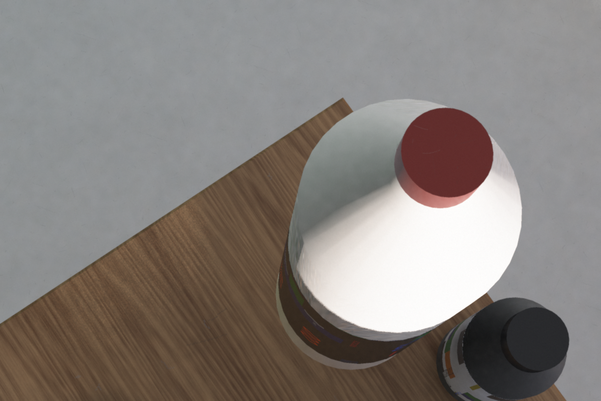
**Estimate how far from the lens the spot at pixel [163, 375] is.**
approximately 0.647 m

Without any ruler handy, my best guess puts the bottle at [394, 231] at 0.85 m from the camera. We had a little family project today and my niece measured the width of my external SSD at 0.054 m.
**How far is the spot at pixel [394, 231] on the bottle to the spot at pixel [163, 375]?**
approximately 0.292 m

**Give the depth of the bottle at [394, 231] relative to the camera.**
approximately 0.393 m

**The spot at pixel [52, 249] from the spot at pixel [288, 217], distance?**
approximately 0.875 m

